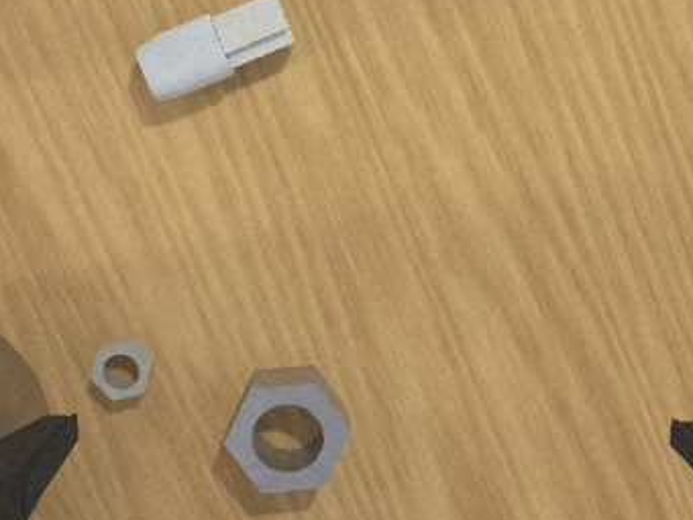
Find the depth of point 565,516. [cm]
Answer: The scene depth at point 565,516 is 24.5 centimeters.
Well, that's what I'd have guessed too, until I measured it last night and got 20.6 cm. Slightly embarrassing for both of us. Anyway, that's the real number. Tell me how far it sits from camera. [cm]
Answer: In camera coordinates, point 565,516 has a depth of 20.6 centimeters.
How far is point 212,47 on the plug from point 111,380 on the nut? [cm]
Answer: As the crow flies, point 212,47 on the plug to point 111,380 on the nut is 6.9 centimeters.
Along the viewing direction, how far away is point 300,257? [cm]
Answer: The distance from the camera to point 300,257 is 19.3 centimeters.
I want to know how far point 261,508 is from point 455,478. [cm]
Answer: Measured in 3D, the distance from point 261,508 to point 455,478 is 4.1 centimeters.
